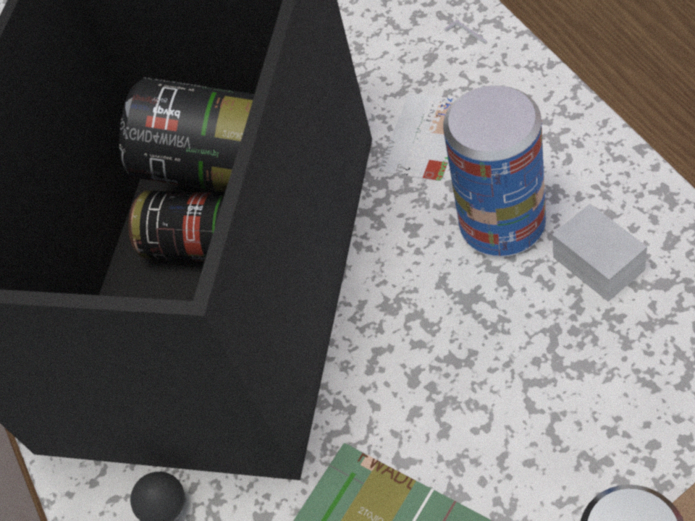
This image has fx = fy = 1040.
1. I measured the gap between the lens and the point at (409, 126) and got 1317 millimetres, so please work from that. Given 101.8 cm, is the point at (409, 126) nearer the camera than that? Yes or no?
No.
